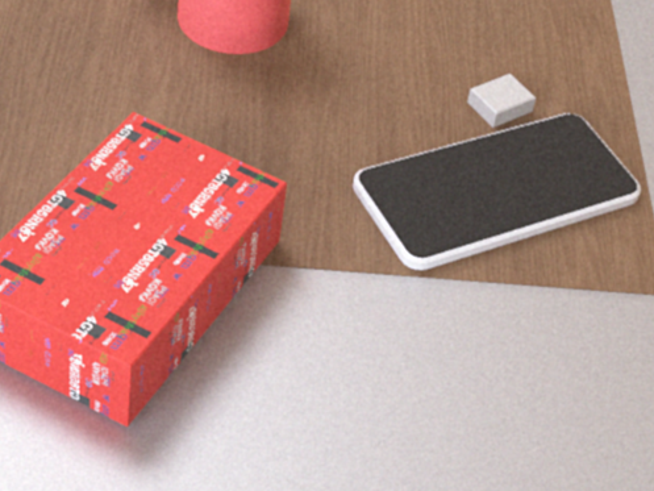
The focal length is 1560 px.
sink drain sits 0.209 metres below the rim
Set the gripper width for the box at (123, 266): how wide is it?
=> 0.1 metres.
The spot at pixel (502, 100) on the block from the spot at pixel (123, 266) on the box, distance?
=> 0.271 metres.
